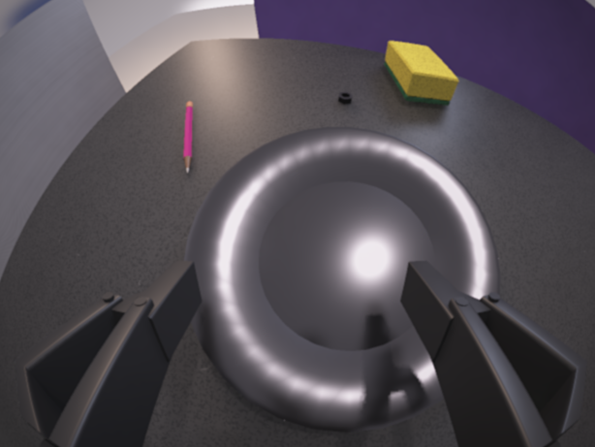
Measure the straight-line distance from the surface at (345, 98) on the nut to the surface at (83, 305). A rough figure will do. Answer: 29 cm
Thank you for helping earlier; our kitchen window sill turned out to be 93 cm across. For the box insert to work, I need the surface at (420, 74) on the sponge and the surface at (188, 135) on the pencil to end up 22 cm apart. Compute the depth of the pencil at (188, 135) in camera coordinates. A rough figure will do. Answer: 21 cm
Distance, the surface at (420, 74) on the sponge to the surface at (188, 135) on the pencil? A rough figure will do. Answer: 23 cm
